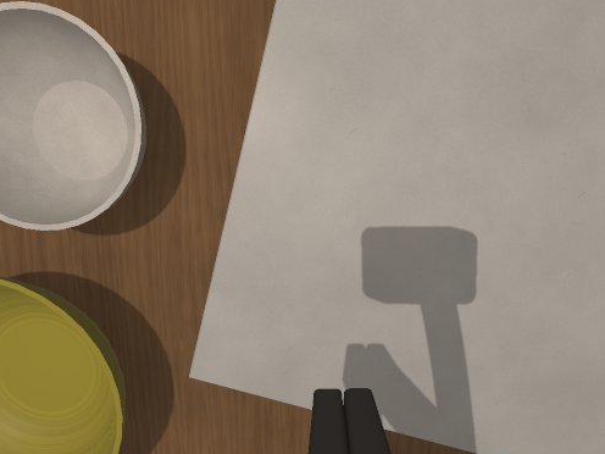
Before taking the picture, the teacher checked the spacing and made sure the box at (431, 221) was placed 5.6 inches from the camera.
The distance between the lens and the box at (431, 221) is 5.6 inches.
